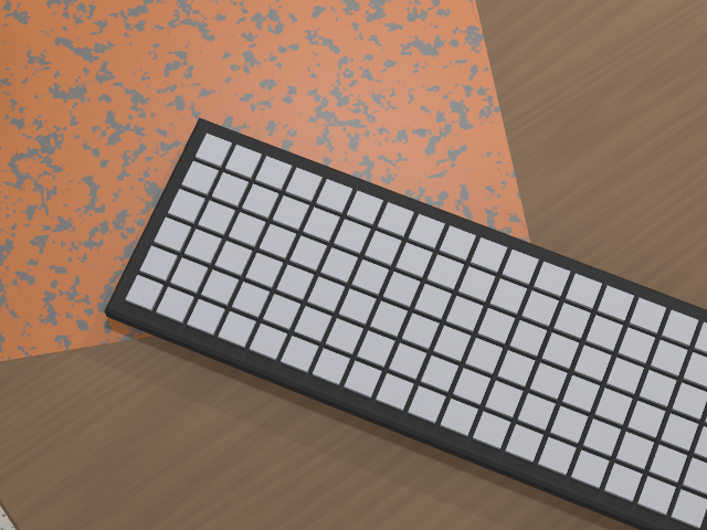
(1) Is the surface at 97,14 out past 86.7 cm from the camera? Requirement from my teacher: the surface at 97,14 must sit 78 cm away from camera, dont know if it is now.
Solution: Yes
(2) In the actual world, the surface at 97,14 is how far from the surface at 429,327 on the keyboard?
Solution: Straight line: 28.7 cm.
